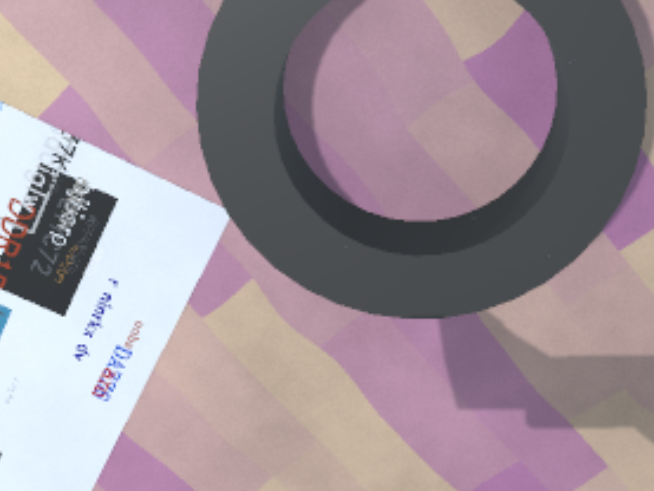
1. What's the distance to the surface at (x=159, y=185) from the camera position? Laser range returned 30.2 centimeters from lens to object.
30.2 centimeters
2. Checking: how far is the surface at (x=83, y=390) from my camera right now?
33.4 centimeters
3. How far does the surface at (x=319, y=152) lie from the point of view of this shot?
29.5 centimeters
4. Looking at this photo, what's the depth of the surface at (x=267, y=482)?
34.5 centimeters
